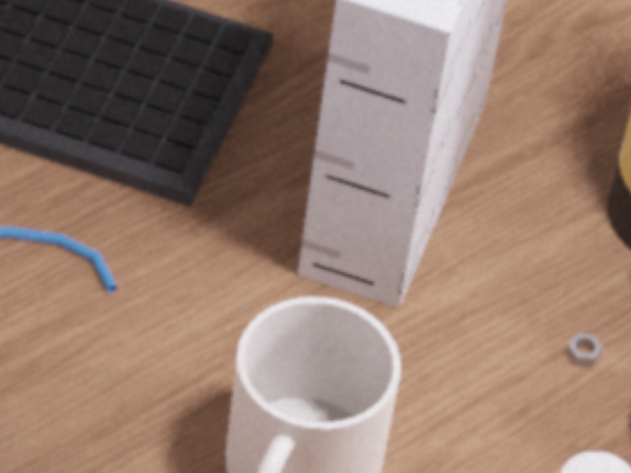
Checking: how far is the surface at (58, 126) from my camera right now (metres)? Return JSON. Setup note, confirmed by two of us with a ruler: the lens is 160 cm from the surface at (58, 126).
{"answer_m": 1.6}
